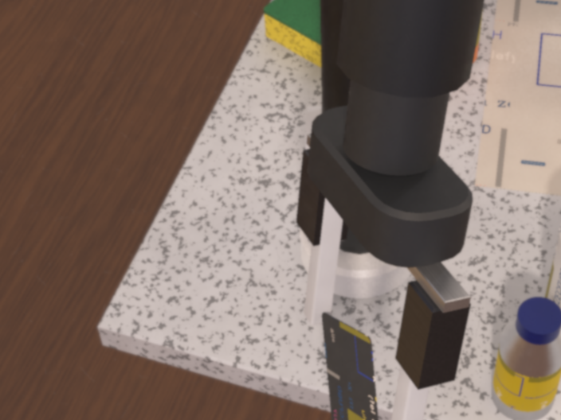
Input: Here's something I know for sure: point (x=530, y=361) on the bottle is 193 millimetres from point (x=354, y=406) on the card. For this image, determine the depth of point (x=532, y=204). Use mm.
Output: Depth: 748 millimetres.
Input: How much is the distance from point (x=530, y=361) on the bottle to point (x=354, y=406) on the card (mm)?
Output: You said it's 193 millimetres.
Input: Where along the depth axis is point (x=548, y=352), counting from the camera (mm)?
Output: The depth is 611 millimetres.
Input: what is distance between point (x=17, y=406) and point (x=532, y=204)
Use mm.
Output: Straight line: 635 millimetres.
